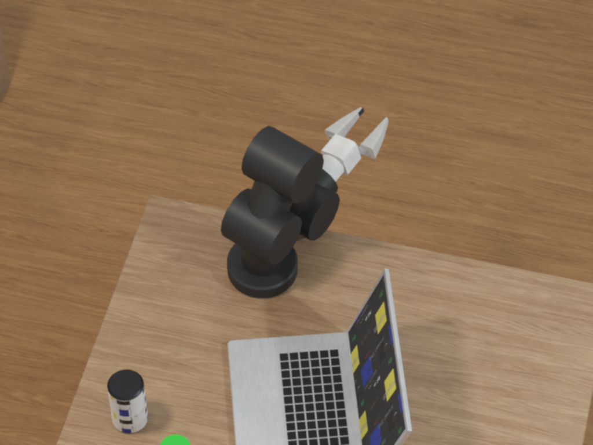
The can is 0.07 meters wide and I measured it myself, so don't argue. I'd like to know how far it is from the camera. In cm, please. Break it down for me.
Physical size ≈ 7.0 cm, as given
Edge pixels: (110, 403), (145, 398)
Size in the image = √((145 − 110)² + (403 − 398)²) = 35 px
Focal length ≈ 1890 px
Depth = focal length × physical size ÷ size in the image = 1890 × 7.0 ÷ 35 = 378.0 cm
